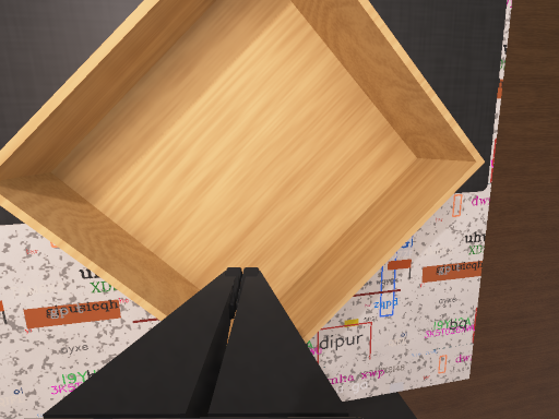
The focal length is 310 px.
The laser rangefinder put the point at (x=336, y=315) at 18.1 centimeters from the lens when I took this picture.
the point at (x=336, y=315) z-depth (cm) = 18.1
